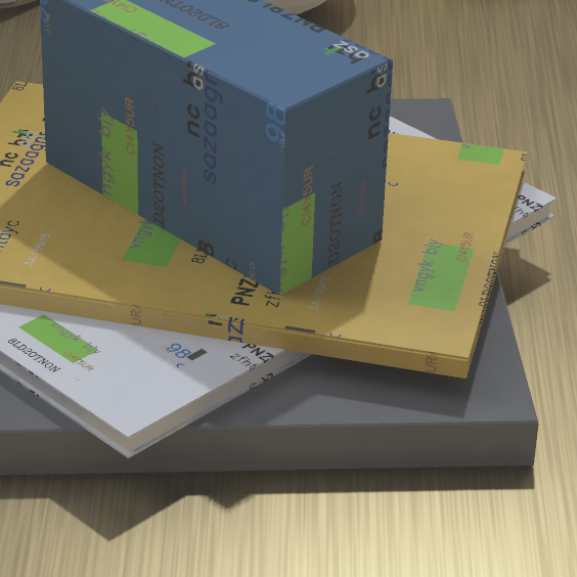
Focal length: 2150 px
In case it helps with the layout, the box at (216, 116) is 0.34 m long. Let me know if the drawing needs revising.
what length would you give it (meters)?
0.34 m, going by the figure you gave.
